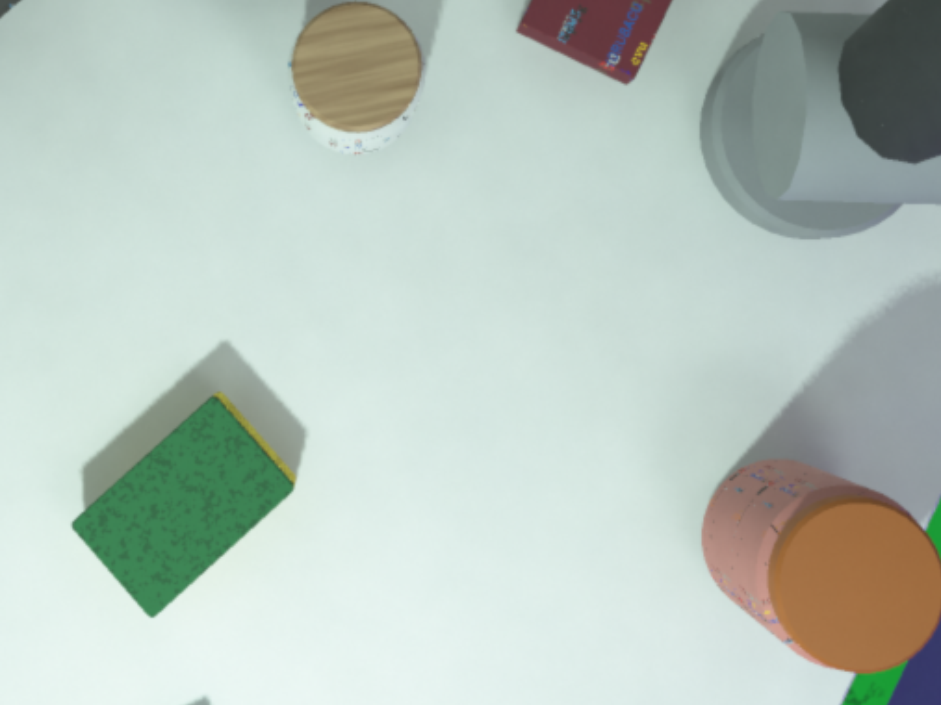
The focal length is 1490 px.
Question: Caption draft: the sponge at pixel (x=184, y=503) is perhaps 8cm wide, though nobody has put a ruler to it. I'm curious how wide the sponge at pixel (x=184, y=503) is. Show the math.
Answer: Depth ≈ 76.5 cm
Opposite edges: (143, 457), (226, 550)
Size in pixels = √((226 − 143)² + (550 − 457)²) = 125 px
Physical size = depth × size in pixels / focal length = 76.5 × 125 / 1490 = 6.4 cm
